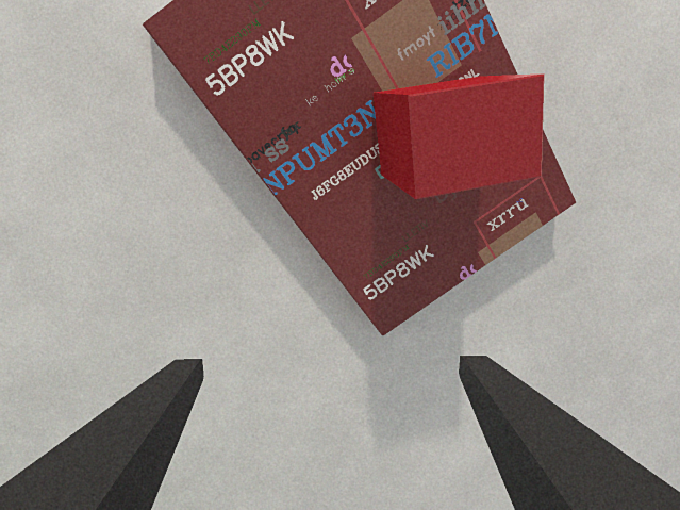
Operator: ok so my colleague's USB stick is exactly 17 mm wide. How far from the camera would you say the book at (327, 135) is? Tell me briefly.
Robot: Around 240 mm.
